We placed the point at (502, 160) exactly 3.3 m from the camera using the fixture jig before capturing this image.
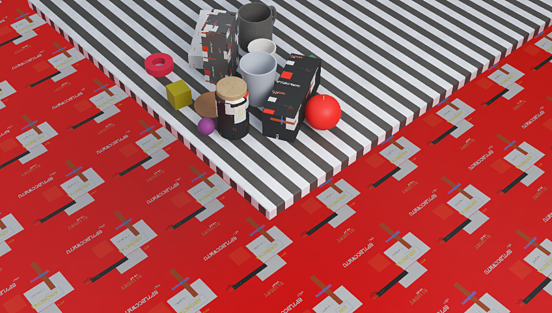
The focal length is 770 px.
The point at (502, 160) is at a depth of 3.3 m.
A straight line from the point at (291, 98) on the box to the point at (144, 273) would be 1.23 m long.
